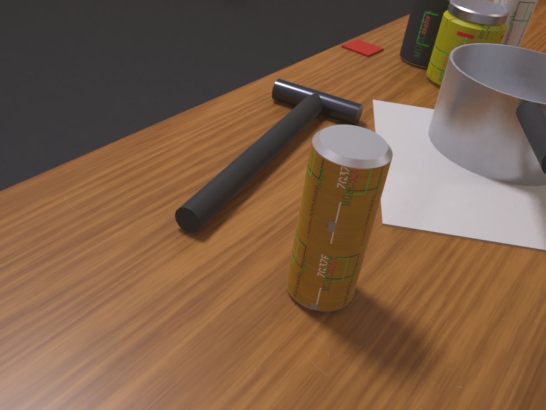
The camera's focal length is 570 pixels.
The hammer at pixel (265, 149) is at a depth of 565 mm.
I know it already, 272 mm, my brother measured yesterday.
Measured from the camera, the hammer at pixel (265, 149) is 272 mm away.
